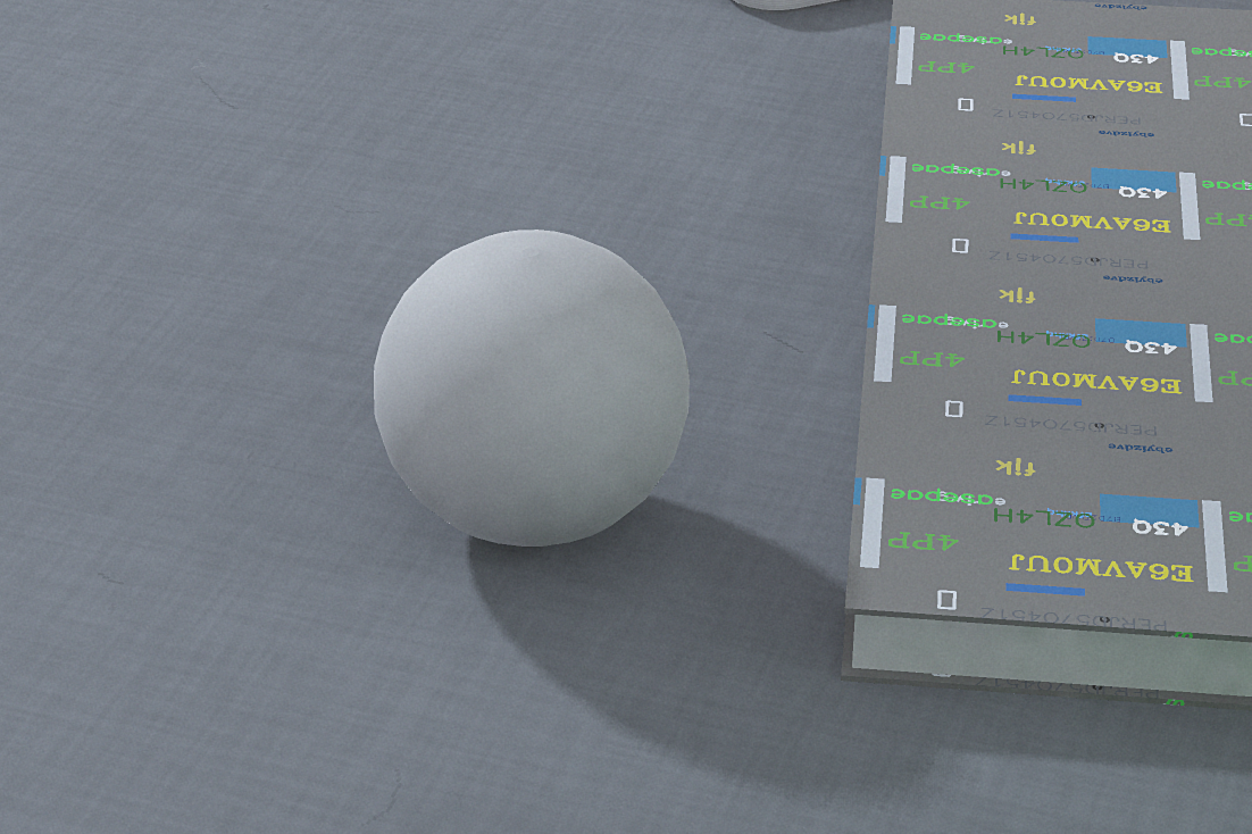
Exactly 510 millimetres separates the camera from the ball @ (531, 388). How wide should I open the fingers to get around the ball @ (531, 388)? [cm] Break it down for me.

Distance from the camera = 51.0 cm, as given
Endpoints: (374, 388), (689, 388)
Size in pixels = 689 - 374 = 315 px
Focal length ~ 3410 px
Real size = distance from the camera * size in pixels / focal length = 51.0 * 315 / 3410 = 4.7 cm
